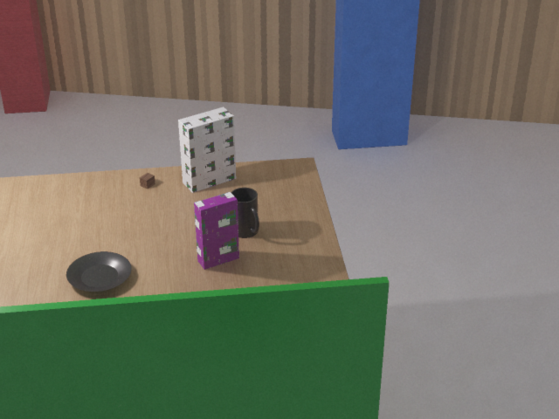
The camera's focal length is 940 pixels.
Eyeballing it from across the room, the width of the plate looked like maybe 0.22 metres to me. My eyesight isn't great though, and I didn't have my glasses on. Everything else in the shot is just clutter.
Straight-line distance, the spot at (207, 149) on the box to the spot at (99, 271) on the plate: 0.49 metres.
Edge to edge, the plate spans 0.16 metres.
